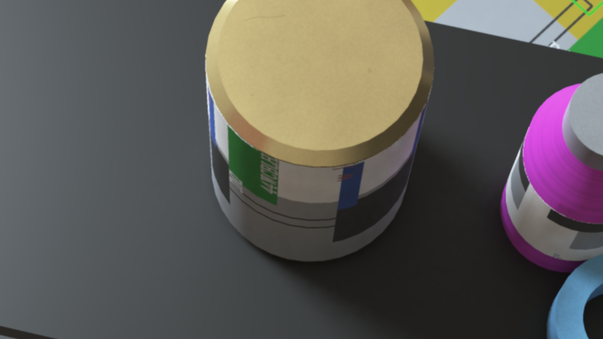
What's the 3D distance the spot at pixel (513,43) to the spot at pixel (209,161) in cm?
12.8
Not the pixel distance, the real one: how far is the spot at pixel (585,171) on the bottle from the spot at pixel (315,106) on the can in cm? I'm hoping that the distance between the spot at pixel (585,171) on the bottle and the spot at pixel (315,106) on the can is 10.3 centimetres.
9.5
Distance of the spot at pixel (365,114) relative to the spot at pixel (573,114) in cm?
7
